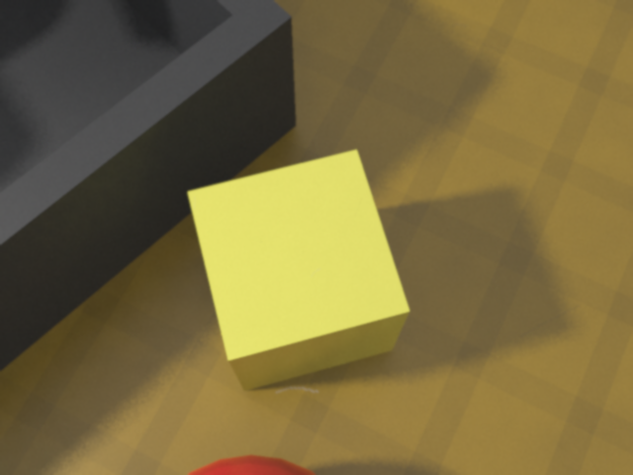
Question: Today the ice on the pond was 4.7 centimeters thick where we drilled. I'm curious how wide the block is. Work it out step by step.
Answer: Depth ≈ 24.4 cm
Edges: (212, 292), (387, 248)
Size in pixels = √((387 − 212)² + (292 − 248)²) = 180 px
Focal length ≈ 780 px
True size = depth × size in pixels / focal length = 24.4 × 180 / 780 = 5.6 cm
